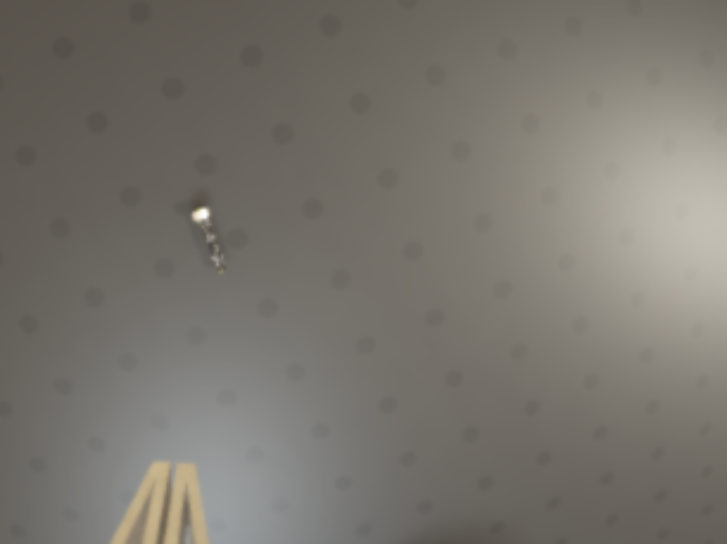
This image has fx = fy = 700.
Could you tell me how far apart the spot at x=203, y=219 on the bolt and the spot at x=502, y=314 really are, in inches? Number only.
5.4
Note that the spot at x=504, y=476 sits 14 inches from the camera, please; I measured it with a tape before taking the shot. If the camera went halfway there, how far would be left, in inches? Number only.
7
